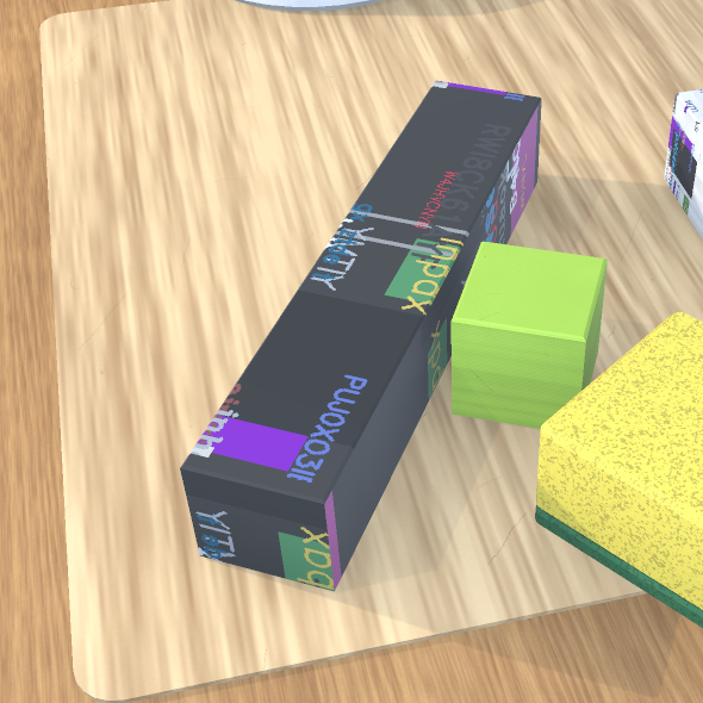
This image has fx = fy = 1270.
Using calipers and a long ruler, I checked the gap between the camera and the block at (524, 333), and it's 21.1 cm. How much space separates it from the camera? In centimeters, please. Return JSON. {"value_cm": 21.1}
